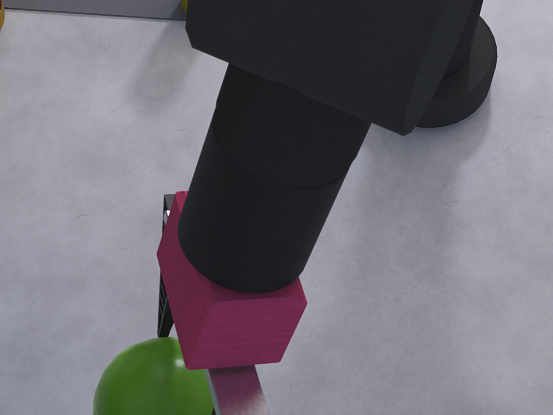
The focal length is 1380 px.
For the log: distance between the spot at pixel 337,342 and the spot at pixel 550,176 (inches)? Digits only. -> 7.8
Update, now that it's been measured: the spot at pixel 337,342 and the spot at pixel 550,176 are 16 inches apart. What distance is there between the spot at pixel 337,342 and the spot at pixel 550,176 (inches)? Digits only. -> 16
